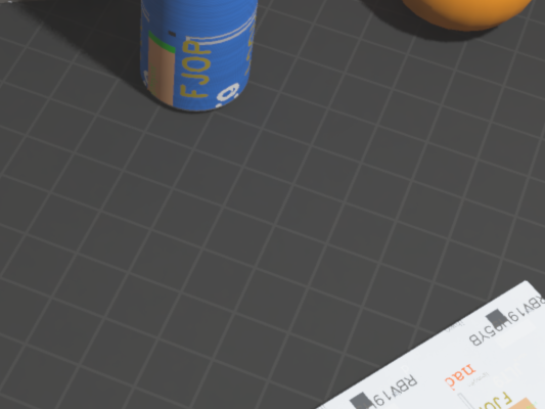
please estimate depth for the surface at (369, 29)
26.8 inches
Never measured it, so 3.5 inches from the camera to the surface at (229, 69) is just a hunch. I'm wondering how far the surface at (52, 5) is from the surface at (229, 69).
4.4 inches
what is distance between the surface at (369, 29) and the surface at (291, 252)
5.7 inches
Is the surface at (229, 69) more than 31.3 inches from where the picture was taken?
no
